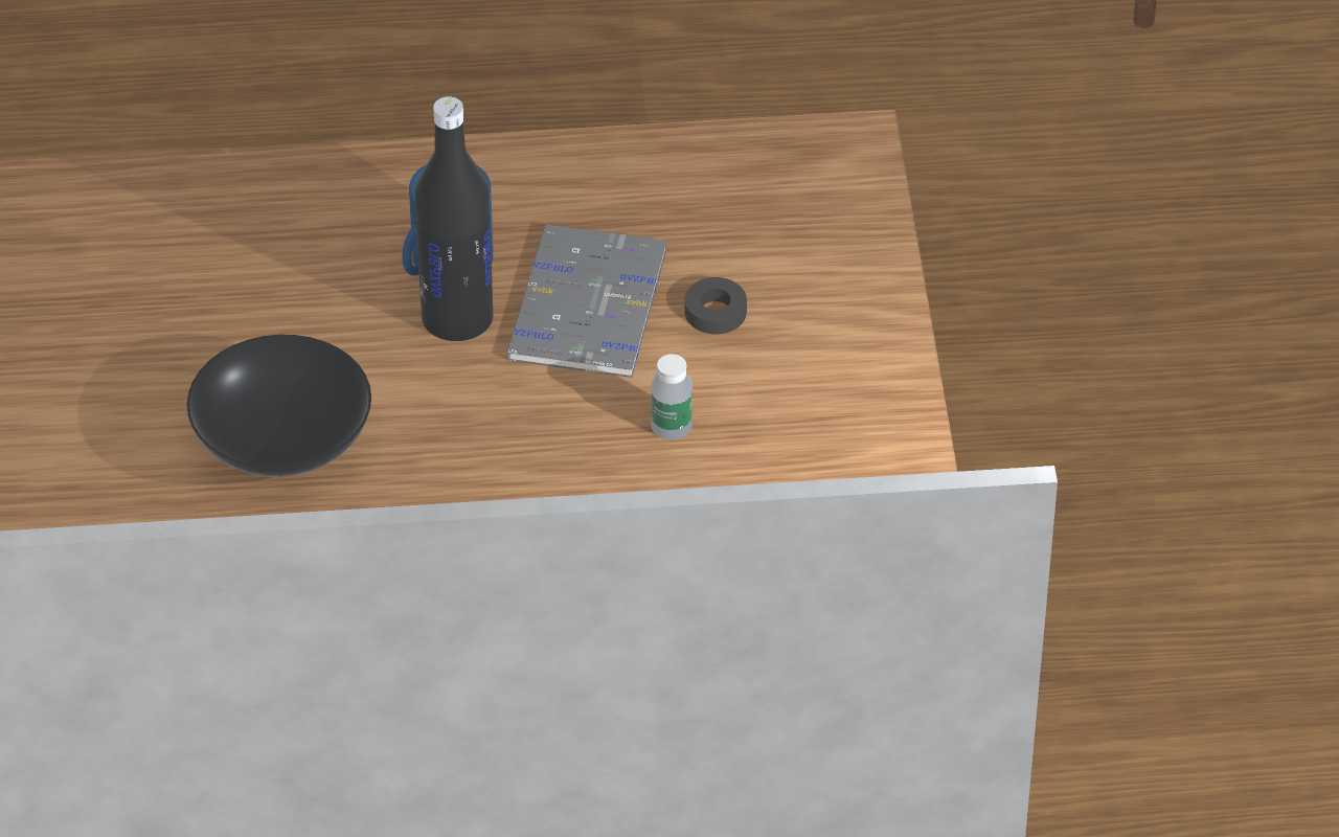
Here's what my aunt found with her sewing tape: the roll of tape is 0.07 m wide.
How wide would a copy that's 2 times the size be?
Going by the figure you gave, it's 0.14 m.

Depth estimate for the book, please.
5.41 m.

